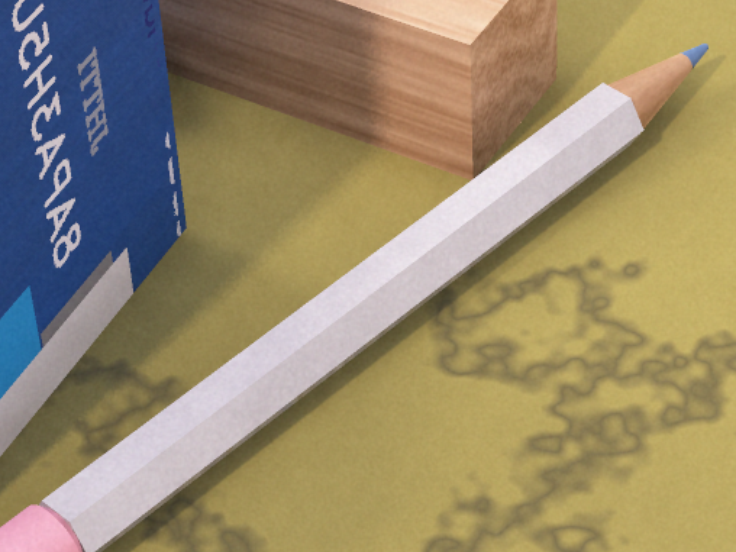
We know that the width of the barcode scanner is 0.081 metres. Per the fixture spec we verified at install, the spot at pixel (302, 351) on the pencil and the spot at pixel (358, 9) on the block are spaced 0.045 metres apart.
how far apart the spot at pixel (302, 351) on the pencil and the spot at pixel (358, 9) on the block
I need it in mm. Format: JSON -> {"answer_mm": 45}
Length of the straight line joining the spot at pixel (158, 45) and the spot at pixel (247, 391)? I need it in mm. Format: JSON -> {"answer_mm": 40}
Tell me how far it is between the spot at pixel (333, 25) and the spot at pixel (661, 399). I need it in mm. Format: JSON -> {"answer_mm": 60}
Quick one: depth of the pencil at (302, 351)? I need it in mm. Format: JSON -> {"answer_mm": 290}
